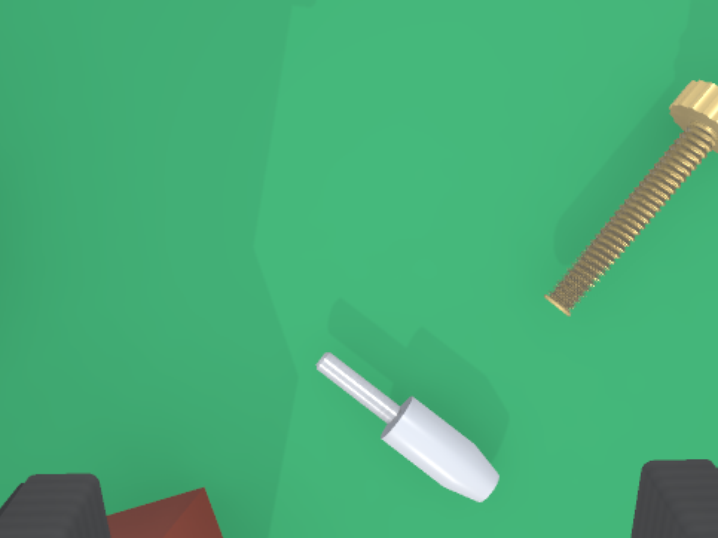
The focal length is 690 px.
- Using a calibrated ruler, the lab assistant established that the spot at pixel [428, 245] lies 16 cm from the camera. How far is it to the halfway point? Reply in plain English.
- It works out to 8 cm.
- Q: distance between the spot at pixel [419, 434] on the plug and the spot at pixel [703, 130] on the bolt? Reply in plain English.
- It comes to 8.7 cm.
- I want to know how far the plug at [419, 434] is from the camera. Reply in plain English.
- The depth is 15.2 cm.
